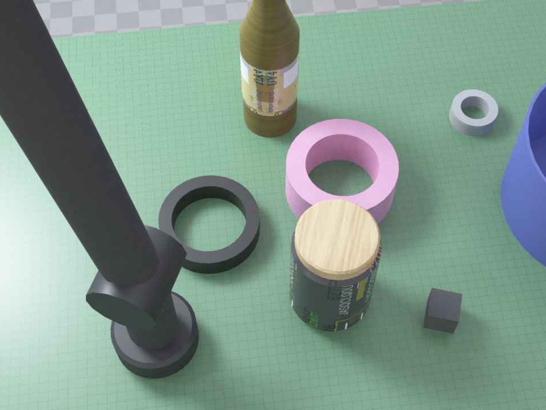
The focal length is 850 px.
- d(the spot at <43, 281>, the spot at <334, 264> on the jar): 31.2cm
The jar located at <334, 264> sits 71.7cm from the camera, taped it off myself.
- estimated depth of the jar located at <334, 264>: 71.7cm
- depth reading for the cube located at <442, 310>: 80cm
